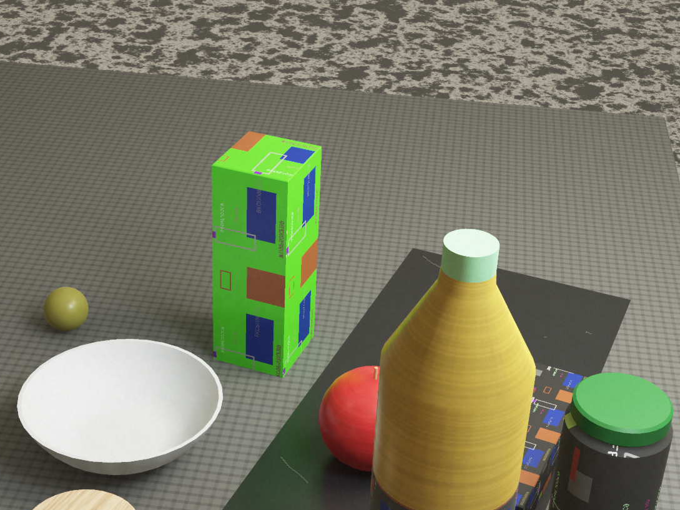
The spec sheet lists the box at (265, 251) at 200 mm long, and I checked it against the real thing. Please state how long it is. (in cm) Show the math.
Real size = 20.0 cm (as stated)
So the length is 20.0 cm.
